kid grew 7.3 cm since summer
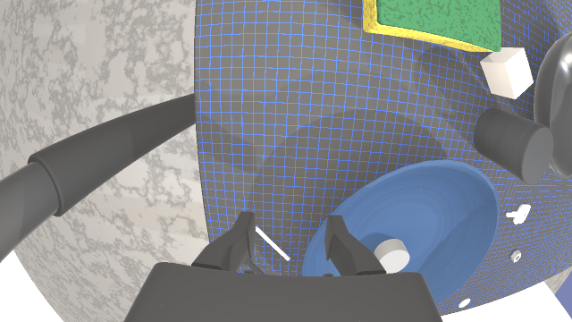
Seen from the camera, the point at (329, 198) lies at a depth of 19.9 cm.
